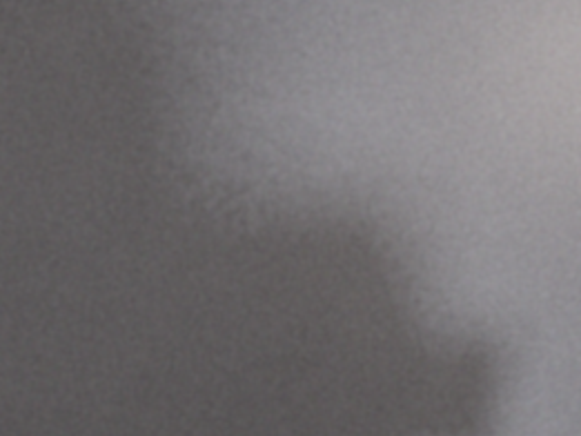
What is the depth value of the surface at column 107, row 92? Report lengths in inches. 5.1 inches
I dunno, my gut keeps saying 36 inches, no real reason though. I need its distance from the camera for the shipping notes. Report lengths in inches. 5.1 inches
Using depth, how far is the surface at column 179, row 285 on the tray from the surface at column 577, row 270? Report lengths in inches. 2.5 inches
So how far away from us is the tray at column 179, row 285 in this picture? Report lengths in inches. 5.4 inches
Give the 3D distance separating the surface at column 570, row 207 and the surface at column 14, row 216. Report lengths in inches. 3.4 inches
